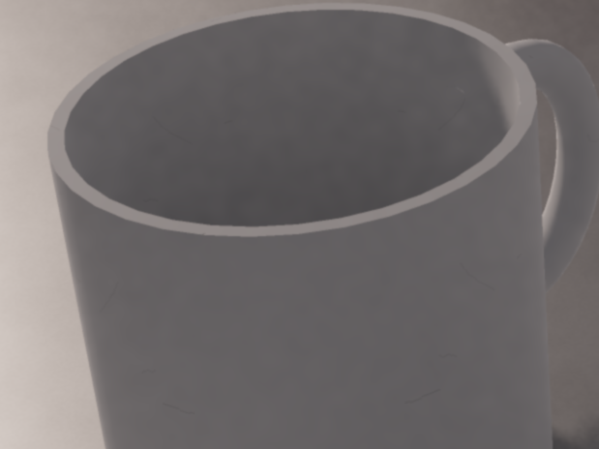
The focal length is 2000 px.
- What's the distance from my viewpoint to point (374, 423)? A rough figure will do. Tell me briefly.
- 13 inches, roughly.
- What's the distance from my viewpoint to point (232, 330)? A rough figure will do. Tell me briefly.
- Roughly 13 inches.
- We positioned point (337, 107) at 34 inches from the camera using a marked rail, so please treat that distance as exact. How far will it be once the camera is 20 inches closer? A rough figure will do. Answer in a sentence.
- It works out to 14 inches.
